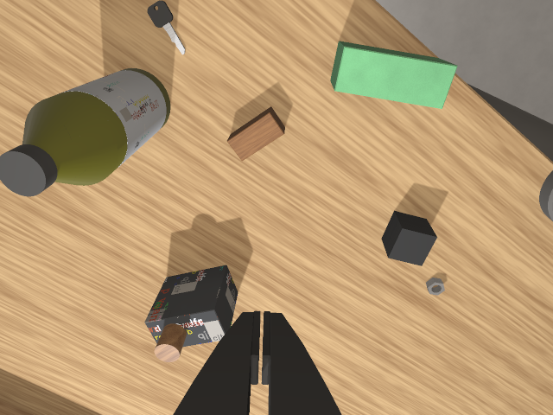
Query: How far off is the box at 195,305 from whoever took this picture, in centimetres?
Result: 44.2 centimetres
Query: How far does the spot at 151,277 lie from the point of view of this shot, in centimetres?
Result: 51.7 centimetres
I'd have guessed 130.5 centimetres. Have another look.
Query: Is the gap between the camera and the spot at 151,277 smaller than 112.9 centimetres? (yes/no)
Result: Yes
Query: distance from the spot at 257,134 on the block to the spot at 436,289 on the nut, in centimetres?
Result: 30.7 centimetres
